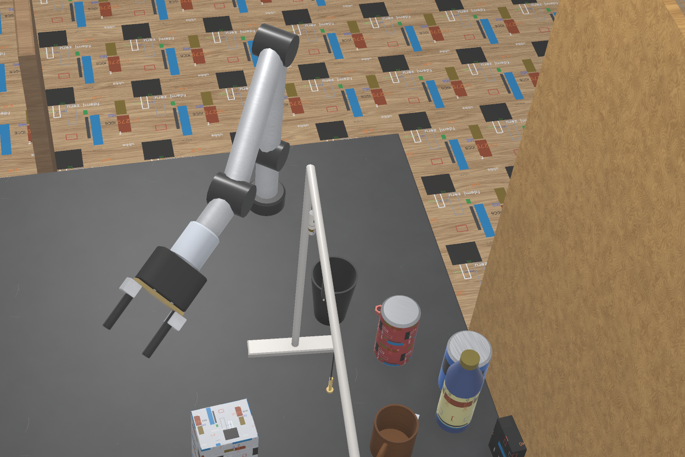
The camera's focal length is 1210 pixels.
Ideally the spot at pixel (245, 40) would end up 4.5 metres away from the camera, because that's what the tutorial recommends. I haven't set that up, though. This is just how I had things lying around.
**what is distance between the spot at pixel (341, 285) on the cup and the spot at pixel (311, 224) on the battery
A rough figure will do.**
That's roughly 0.4 metres.

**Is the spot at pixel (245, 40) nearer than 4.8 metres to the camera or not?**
Yes.

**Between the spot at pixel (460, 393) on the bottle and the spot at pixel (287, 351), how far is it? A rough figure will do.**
Close to 0.3 metres.

